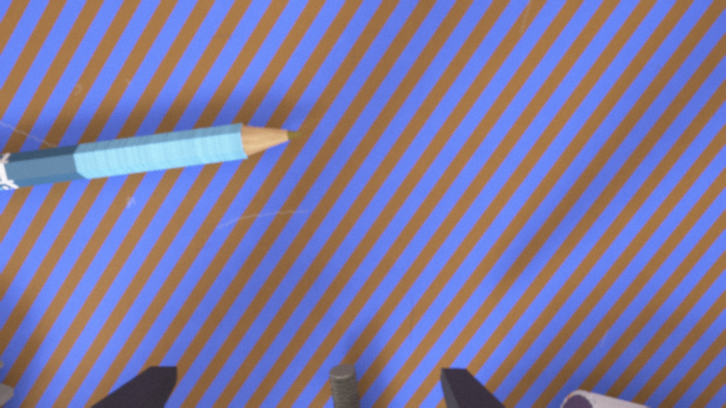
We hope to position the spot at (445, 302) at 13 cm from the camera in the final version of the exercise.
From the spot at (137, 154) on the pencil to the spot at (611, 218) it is 13.2 cm.
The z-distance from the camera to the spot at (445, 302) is 15.3 cm.
